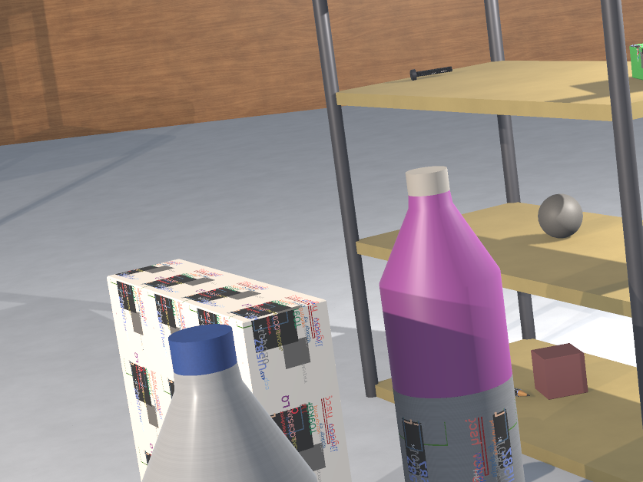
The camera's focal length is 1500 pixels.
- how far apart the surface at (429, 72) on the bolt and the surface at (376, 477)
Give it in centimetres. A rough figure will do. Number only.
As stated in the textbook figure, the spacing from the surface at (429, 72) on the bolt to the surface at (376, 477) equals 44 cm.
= 44
